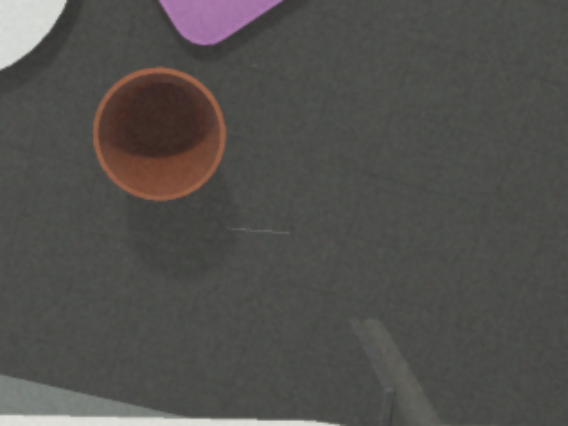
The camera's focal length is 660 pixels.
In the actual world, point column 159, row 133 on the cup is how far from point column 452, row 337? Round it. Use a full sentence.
Going straight from point column 159, row 133 on the cup to point column 452, row 337 covers 30 cm.

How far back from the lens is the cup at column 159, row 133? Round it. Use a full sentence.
The depth of the cup at column 159, row 133 is 50 cm.

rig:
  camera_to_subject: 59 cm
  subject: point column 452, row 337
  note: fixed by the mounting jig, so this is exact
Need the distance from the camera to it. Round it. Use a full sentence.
Along the camera's viewing axis, point column 452, row 337 is 59 cm out.

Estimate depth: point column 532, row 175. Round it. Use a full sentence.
Relative to the camera, point column 532, row 175 sits at a depth of 56 cm.

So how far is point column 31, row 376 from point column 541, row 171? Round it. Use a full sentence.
In the real scene, point column 31, row 376 and point column 541, row 171 are separated by 45 cm, point to point.

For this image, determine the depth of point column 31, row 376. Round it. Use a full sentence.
Relative to the camera, point column 31, row 376 sits at a depth of 54 cm.

